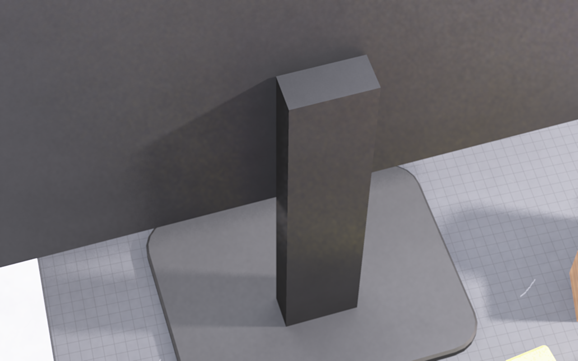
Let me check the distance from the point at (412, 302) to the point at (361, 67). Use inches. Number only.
10.8
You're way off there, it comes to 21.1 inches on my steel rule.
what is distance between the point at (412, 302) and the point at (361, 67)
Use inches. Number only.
21.1
